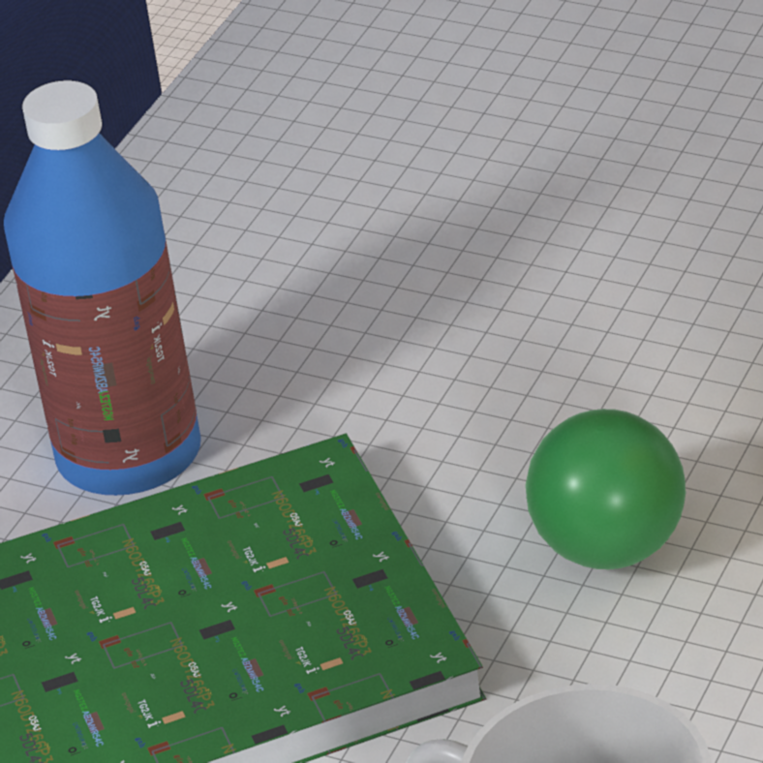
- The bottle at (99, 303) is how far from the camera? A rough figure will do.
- 4 feet.
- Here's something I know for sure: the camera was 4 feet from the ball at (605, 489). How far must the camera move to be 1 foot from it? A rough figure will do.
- 3 feet.
